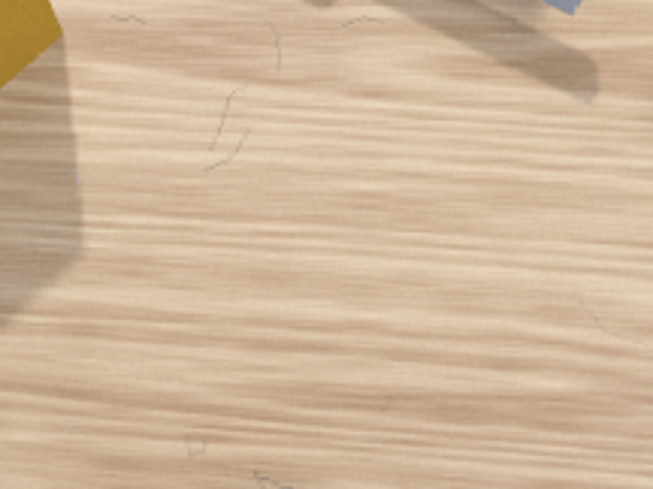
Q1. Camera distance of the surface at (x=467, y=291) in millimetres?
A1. 148 millimetres.

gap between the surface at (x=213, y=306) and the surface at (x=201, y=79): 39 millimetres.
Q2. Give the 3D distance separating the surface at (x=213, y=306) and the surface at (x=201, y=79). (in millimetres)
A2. 39 millimetres.

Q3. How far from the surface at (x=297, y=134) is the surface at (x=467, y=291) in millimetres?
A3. 37 millimetres.

